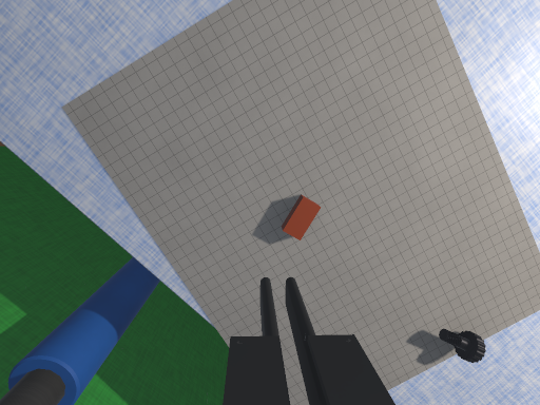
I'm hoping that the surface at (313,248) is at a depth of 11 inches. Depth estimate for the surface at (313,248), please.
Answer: ~15.5 inches
